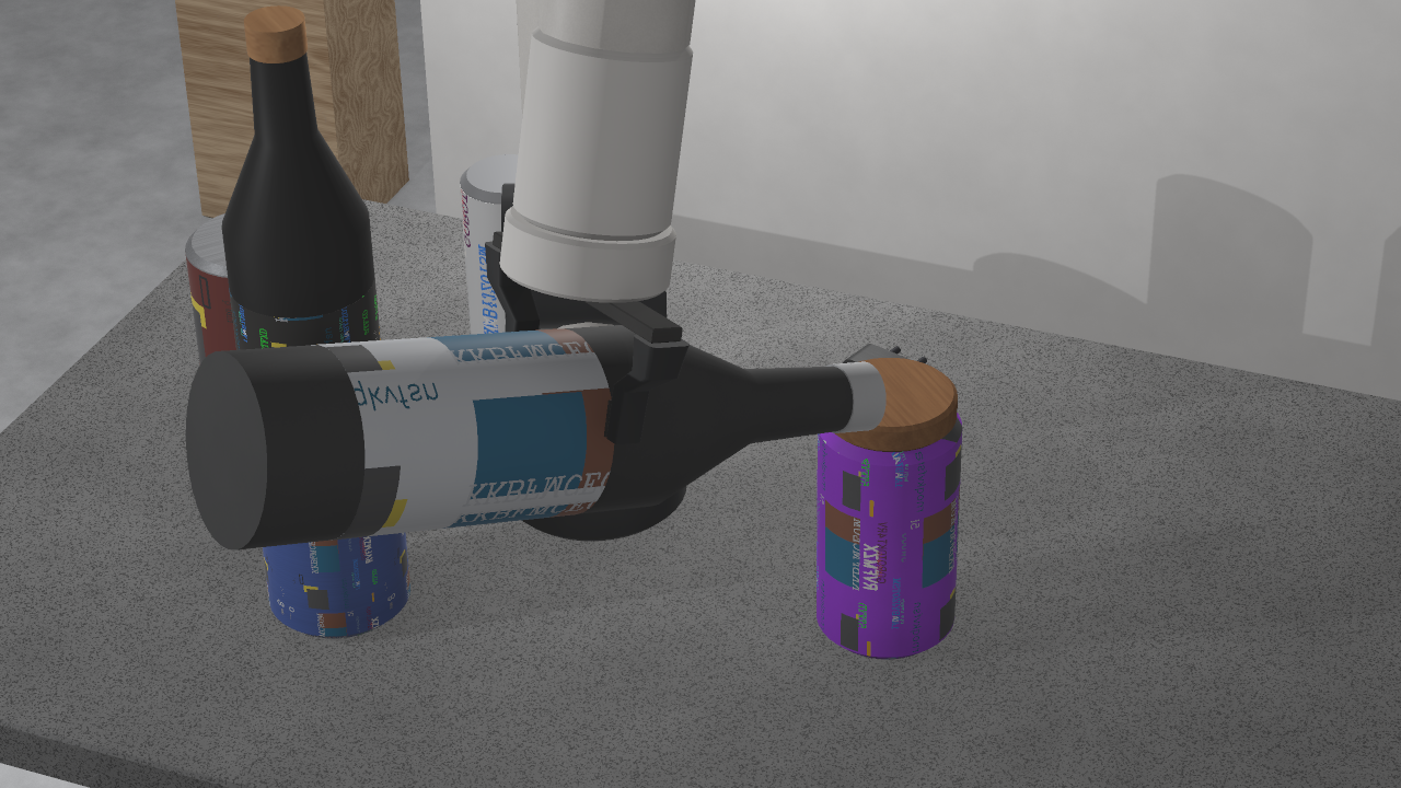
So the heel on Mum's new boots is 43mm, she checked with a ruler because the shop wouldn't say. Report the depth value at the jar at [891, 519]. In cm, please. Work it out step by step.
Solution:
Real size ≈ 15.4 cm
Edges: (886, 658), (891, 358)
Apparent size = √((891 - 886)² + (658 - 358)²) = 300 px
Focal length ≈ 2920 px
Depth = focal length × real size / apparent size = 2920 × 15.4 / 300 = 149.9 cm
